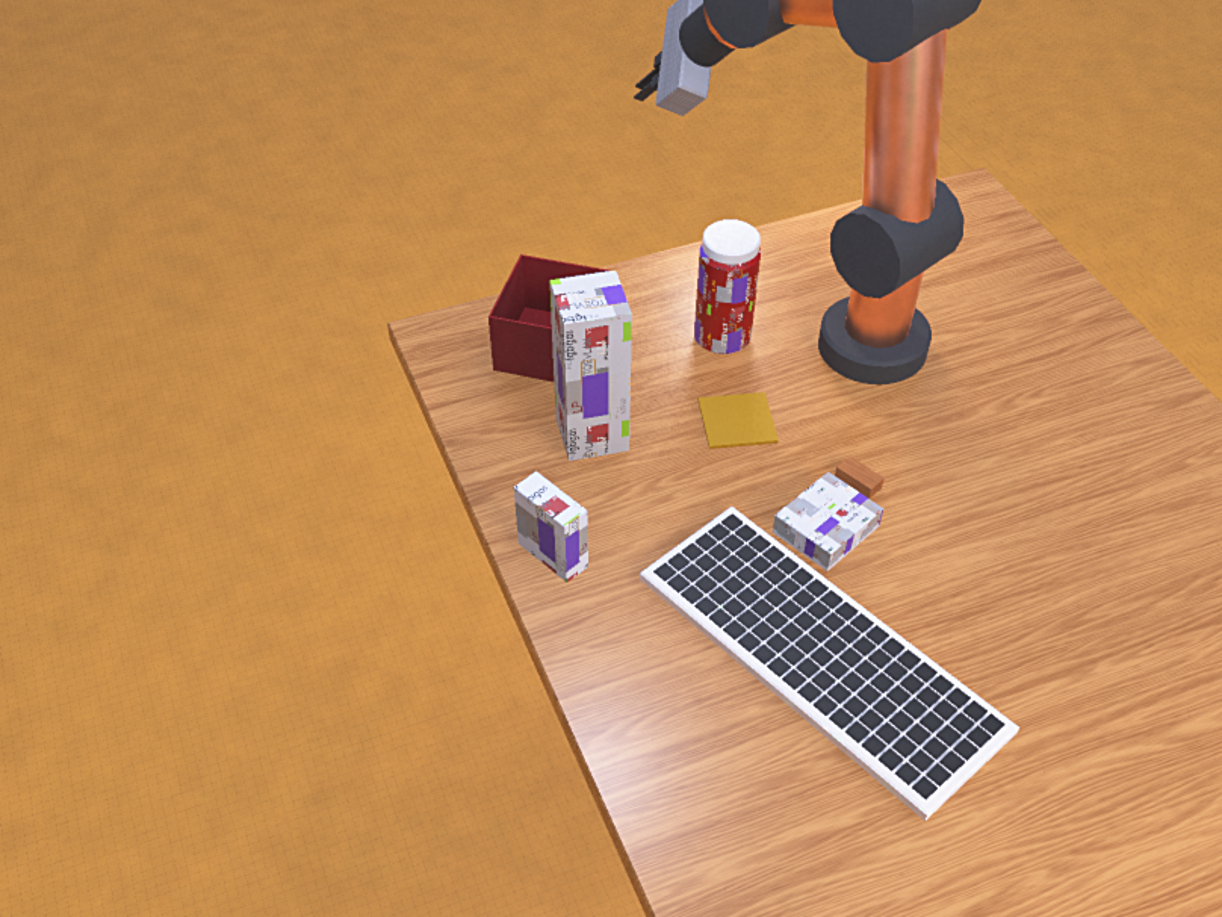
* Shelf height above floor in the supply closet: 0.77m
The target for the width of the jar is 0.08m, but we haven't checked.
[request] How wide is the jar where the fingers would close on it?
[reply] 0.06m
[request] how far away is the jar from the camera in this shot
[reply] 1.38m
